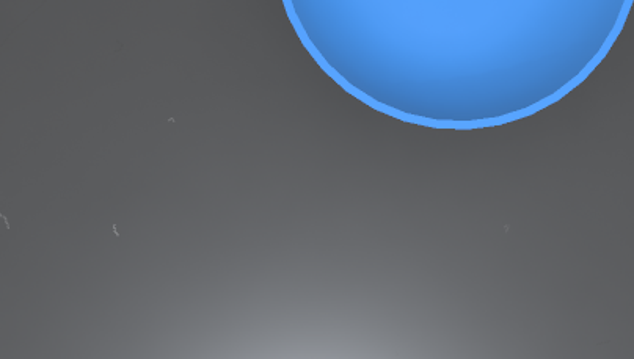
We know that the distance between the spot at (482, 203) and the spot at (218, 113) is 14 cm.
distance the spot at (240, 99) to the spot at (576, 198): 17.7 cm
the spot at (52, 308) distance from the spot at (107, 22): 14.5 cm
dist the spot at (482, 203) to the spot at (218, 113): 14 cm
